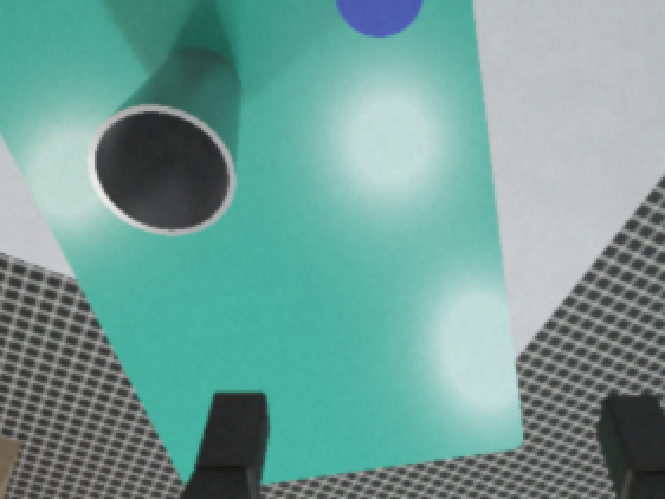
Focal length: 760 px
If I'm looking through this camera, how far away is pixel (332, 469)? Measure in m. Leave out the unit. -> 0.66
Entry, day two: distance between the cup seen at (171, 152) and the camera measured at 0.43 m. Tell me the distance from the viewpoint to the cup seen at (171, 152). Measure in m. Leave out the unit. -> 0.43
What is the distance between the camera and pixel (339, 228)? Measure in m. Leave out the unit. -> 0.5
